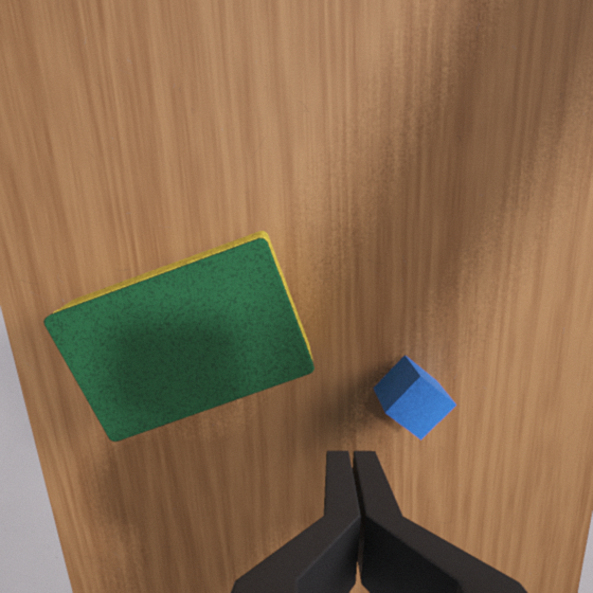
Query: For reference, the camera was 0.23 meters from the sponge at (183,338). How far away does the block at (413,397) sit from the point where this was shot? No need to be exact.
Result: about 0.25 meters
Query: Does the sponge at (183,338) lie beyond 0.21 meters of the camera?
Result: yes
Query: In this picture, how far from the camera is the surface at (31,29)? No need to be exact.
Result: about 0.22 meters
